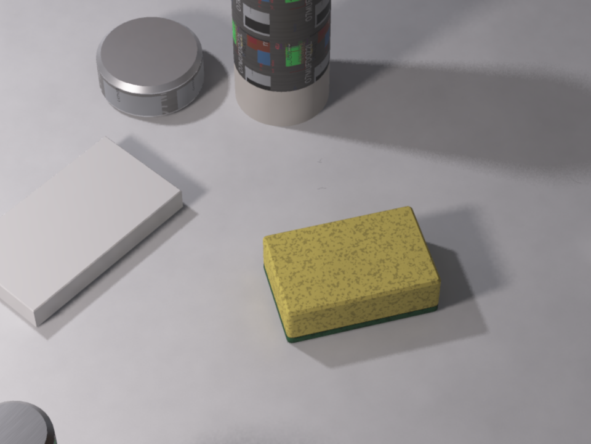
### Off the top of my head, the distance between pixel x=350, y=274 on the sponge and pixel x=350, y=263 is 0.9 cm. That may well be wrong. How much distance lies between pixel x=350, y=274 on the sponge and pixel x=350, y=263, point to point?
1 cm.

